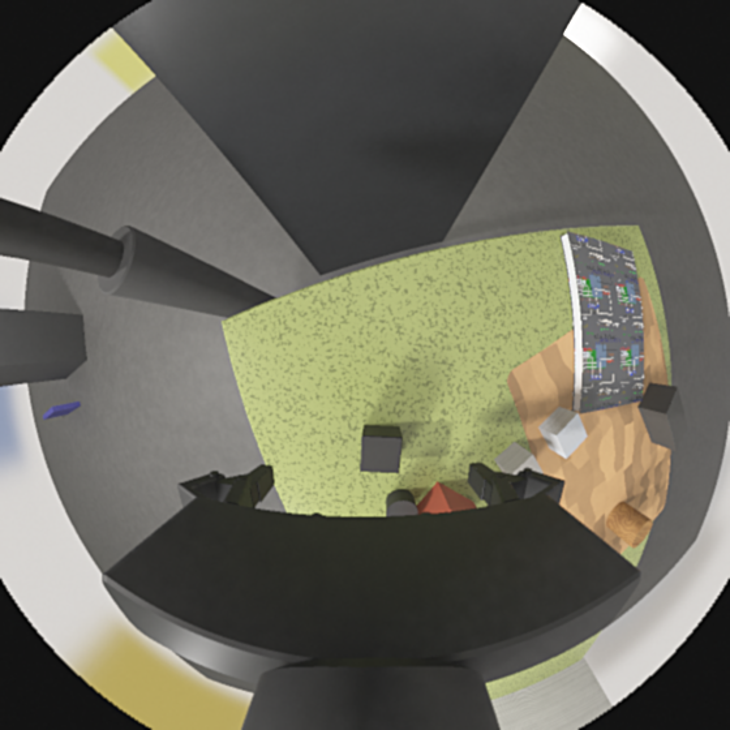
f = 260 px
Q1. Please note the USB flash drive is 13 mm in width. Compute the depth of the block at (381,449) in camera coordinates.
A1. Maybe 181 mm.

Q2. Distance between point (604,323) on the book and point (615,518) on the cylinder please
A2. Approximately 259 mm.

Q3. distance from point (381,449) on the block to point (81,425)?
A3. Around 2604 mm, point to point.

